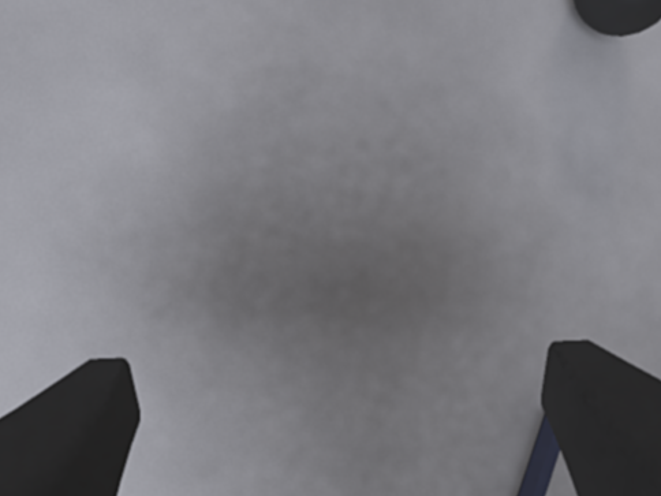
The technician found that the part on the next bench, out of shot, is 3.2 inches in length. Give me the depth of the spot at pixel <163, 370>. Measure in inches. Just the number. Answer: 8.5
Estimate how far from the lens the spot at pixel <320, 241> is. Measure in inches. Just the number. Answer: 9.4
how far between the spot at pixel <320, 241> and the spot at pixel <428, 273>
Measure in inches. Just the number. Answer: 1.7
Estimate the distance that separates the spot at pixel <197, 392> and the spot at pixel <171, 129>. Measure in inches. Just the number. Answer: 3.5
